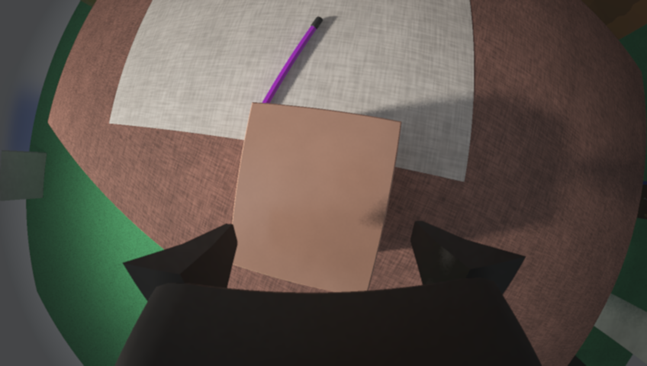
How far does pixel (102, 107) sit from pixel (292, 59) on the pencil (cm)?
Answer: ~33.1 cm
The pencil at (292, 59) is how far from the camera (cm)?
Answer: ~19.8 cm
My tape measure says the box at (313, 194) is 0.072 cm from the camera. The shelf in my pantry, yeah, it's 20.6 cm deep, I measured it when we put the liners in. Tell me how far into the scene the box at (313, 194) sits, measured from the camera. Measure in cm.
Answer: It looks closer to 12.1 cm, so I'd double-check that 0.072 cm.
